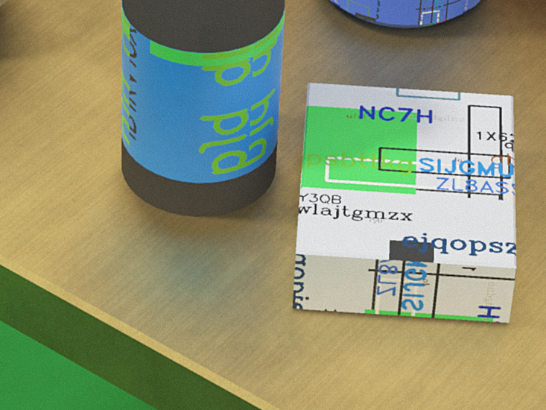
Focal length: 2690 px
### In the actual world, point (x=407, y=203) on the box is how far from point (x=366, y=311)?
Roughly 0.037 m in a straight line.

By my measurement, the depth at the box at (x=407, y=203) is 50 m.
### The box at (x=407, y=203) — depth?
About 0.859 m, going by the photo. Is 50 m a typo?

